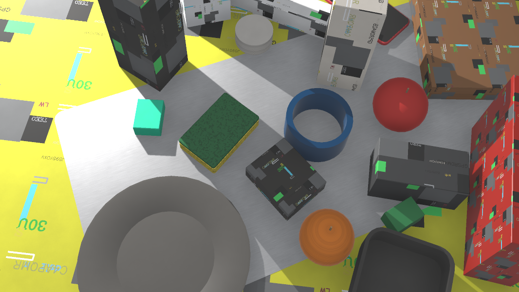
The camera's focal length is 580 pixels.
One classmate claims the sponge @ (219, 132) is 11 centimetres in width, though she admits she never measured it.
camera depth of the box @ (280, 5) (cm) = 92
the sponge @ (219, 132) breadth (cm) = 7
